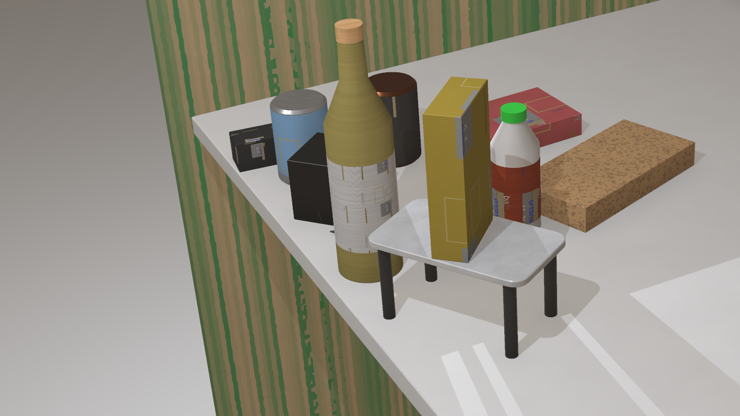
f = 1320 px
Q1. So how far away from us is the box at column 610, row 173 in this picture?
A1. 1.6 m or so.

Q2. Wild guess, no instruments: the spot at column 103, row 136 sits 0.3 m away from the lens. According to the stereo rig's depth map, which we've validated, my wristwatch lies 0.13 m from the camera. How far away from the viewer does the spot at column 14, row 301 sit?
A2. That's 3.2 m.

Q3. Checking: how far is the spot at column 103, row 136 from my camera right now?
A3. Close to 4 m.

